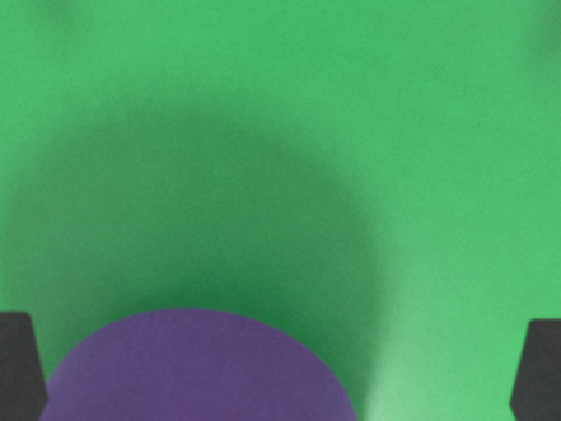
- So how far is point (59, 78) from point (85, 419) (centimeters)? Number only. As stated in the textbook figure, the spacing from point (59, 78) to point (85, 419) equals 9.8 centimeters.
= 9.8
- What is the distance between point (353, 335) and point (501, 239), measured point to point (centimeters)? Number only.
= 6
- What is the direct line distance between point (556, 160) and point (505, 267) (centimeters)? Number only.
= 3.8
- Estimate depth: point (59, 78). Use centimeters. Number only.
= 18.3
